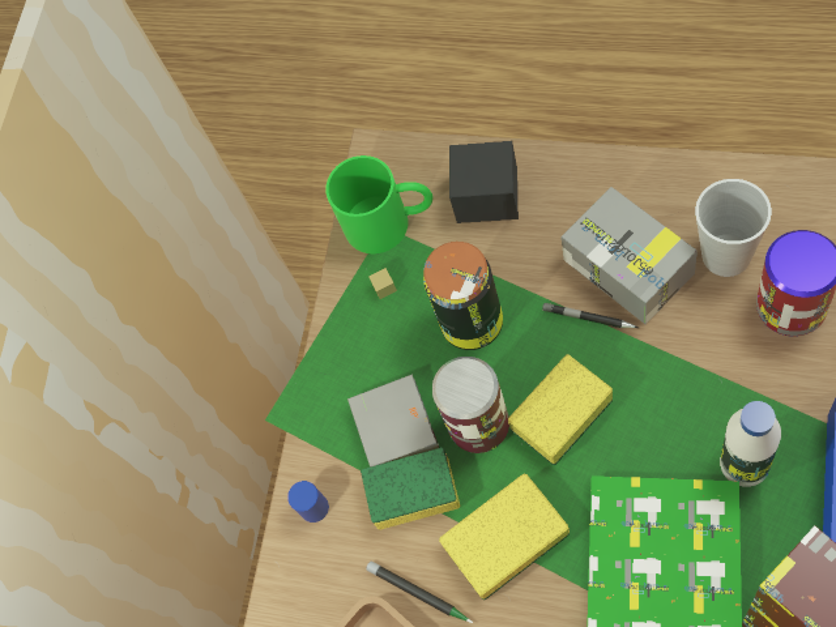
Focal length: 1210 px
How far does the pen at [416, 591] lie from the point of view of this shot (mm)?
1235
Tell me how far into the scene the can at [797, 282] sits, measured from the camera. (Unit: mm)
1194
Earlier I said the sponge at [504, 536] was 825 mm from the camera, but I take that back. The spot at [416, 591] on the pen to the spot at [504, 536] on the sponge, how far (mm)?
107
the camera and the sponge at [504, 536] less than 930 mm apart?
No.
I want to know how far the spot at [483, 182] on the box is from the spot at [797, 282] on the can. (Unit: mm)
358
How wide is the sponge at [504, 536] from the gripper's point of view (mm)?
77
